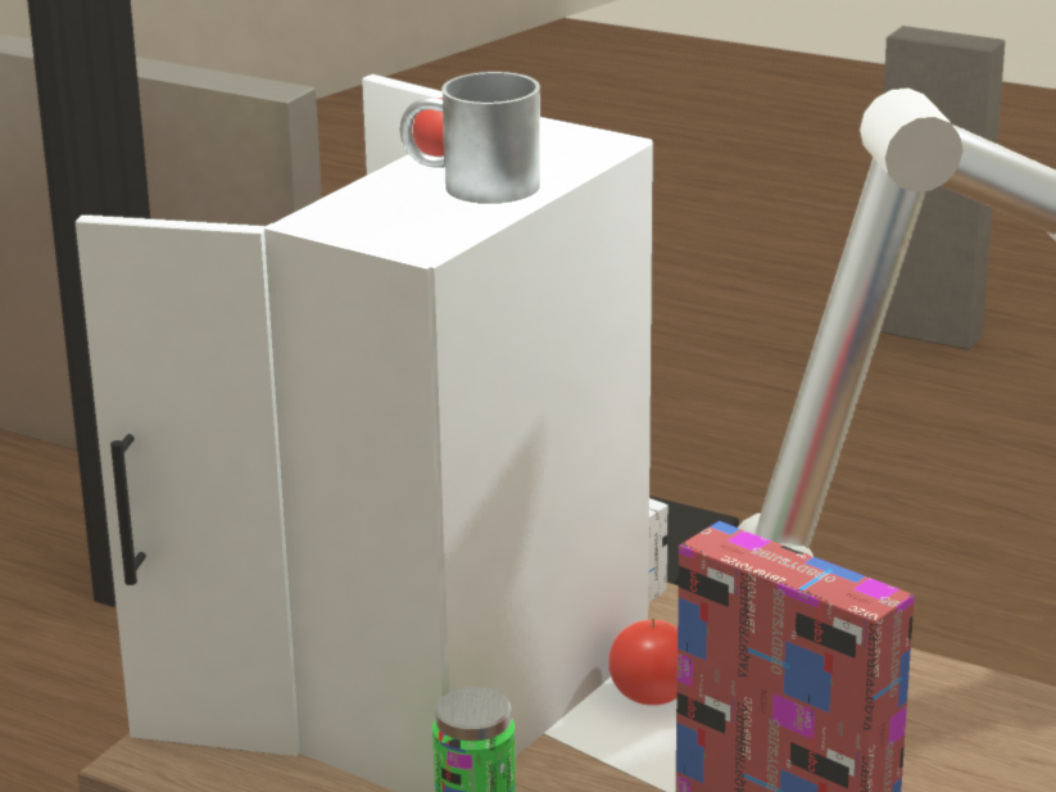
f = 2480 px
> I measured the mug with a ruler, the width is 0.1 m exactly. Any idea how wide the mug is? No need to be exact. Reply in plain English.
0.1 m
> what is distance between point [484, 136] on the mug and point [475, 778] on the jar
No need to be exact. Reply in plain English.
I get 0.4 m.
